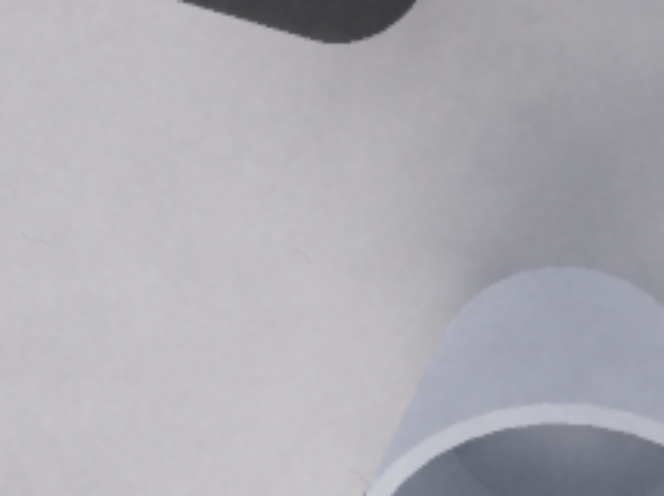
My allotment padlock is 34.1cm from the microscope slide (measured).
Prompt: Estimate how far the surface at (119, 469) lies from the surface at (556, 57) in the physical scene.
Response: roughly 18.5cm

